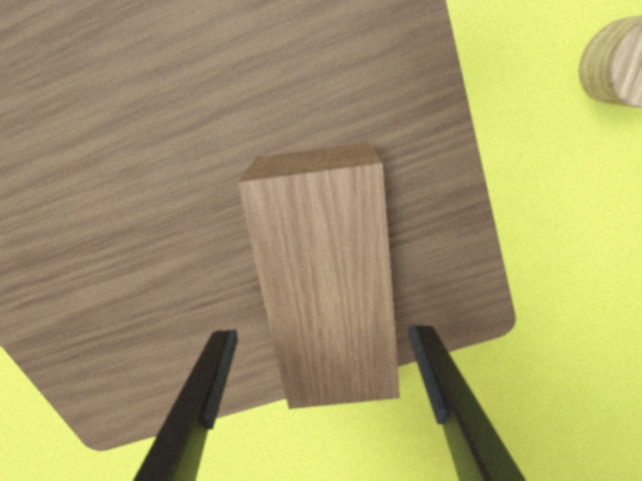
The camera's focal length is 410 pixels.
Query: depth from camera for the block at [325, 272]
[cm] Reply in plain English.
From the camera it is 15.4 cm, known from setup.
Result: The block at [325, 272] is at a depth of 15.4 cm.
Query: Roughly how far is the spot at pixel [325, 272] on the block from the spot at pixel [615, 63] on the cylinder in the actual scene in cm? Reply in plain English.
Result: The Euclidean distance from the spot at pixel [325, 272] on the block to the spot at pixel [615, 63] on the cylinder measures 12.8 cm.
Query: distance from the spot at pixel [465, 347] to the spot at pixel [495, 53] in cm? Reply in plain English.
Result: The spot at pixel [465, 347] and the spot at pixel [495, 53] are 14.6 cm apart.
